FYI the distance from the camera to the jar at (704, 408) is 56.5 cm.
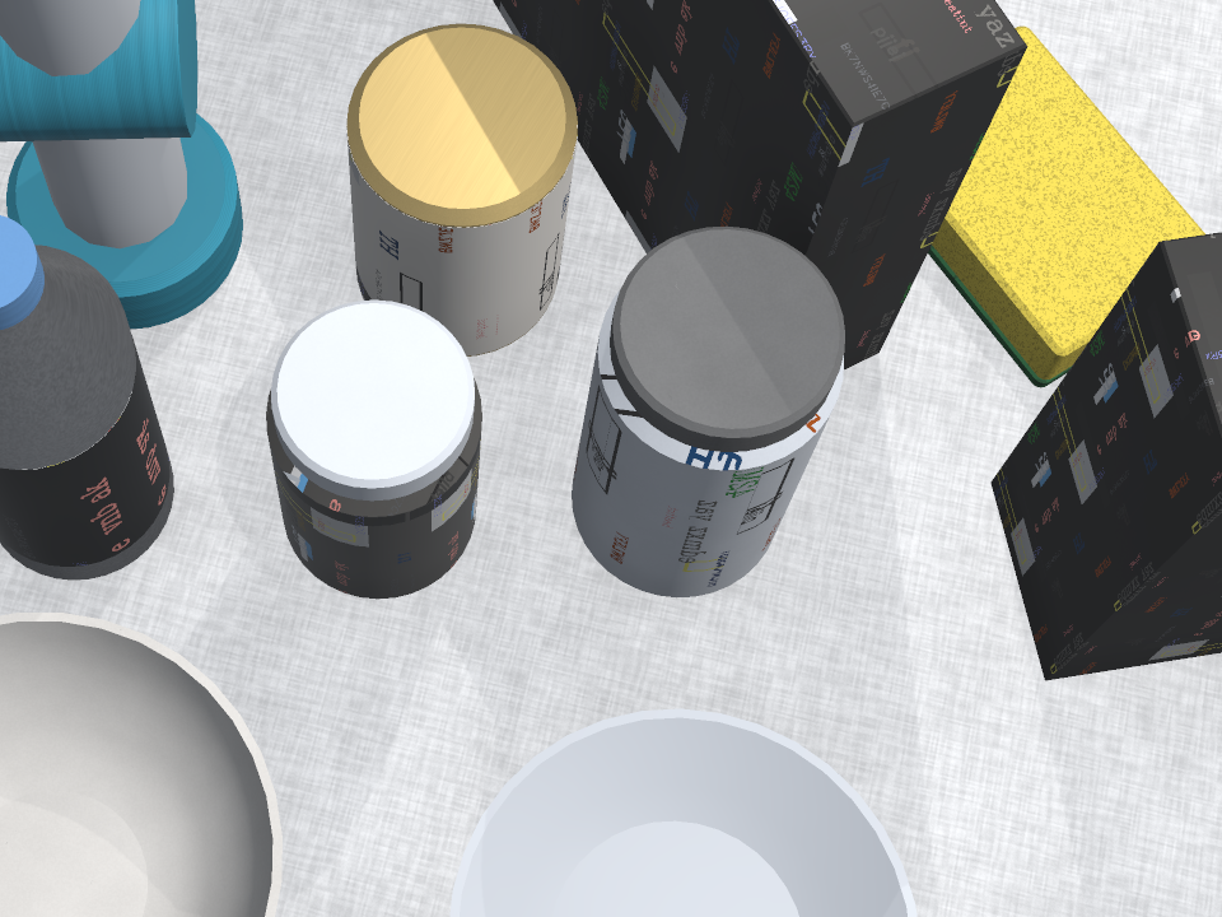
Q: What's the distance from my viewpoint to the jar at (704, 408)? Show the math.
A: Distance from the camera = 56.5 cm (as stated)
There's nothing to calculate: the depth is 56.5 cm.
